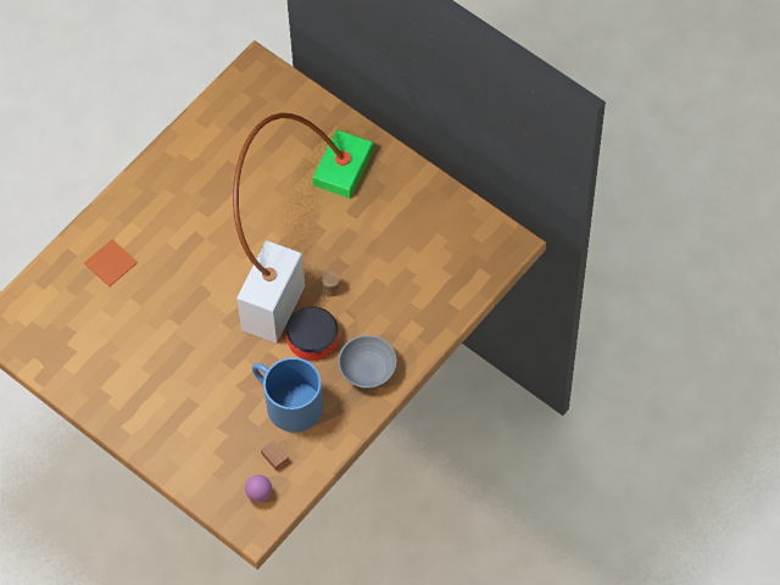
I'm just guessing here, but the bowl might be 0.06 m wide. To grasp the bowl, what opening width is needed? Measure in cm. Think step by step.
Distance from the camera ≈ 393.7 cm
Opposite edges: (347, 380), (386, 341)
Apparent size = √((386 − 347)² + (380 − 341)²) = 55 px
Focal length ≈ 2420 px
True size = distance from the camera × apparent size ÷ focal length = 393.7 × 55 ÷ 2420 = 8.9 cm
